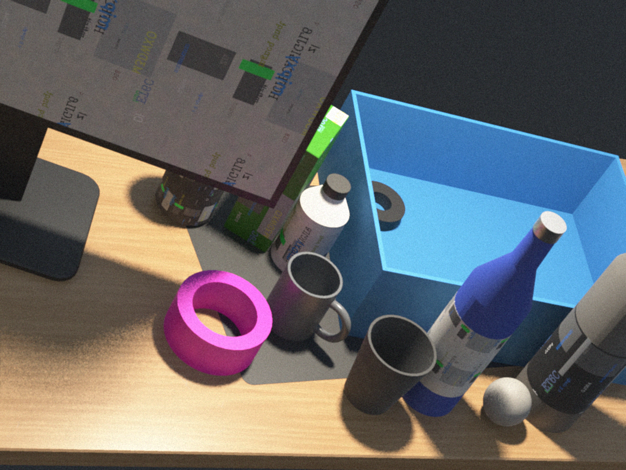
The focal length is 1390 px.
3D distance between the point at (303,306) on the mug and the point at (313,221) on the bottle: 0.11 meters
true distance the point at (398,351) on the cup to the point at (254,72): 0.38 meters
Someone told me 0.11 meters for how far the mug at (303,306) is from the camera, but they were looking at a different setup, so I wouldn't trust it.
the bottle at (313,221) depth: 1.6 meters
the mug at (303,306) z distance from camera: 1.55 meters
